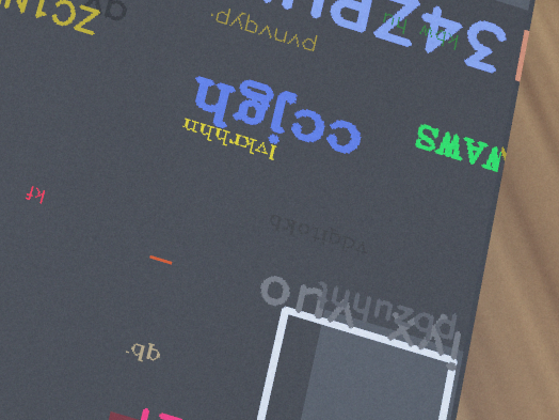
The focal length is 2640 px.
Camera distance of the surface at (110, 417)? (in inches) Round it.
Approximately 14 in.
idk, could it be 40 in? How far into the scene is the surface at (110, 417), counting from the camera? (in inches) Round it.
14 in.
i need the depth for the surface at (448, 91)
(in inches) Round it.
15 in, roughly.
